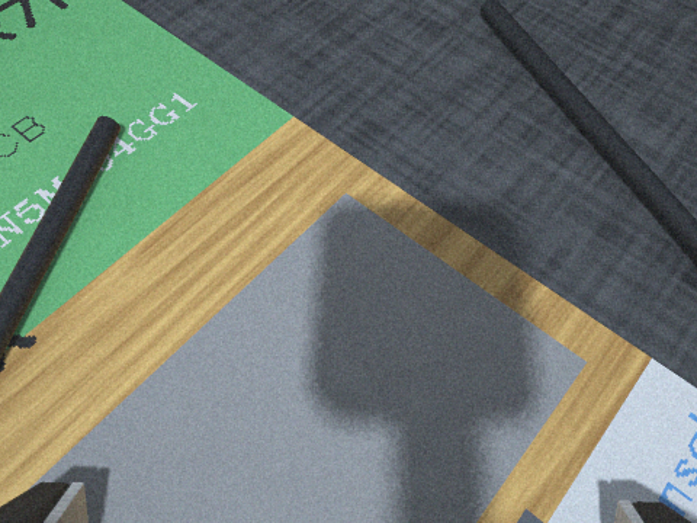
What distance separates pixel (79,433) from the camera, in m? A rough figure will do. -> 0.11
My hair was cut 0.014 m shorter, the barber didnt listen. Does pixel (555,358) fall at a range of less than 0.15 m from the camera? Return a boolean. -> True
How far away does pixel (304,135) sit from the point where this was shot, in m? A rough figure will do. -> 0.15
